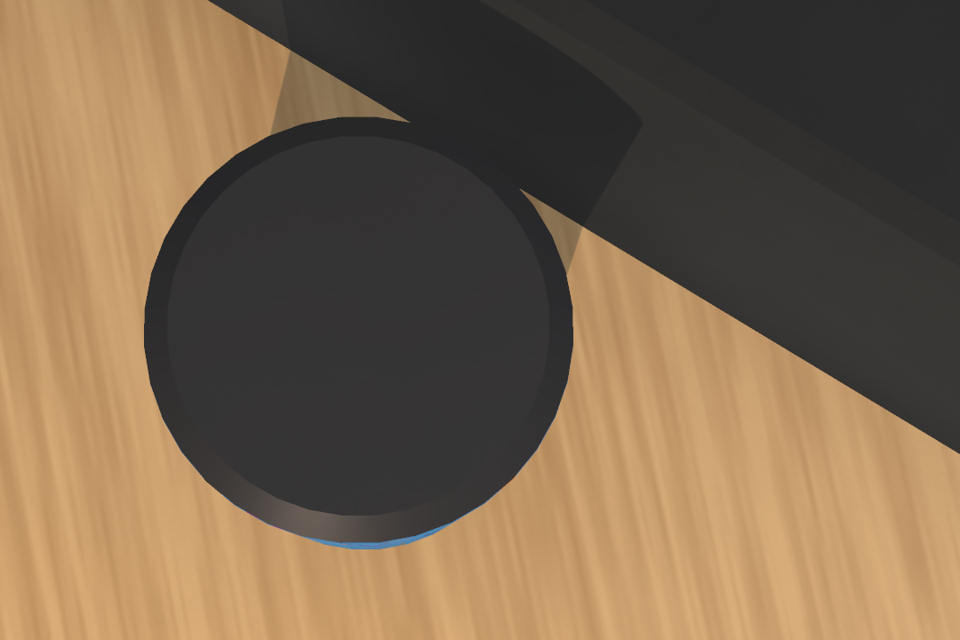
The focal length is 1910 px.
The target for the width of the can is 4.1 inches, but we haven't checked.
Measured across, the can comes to 2.6 inches.
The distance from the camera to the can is 11.3 inches.
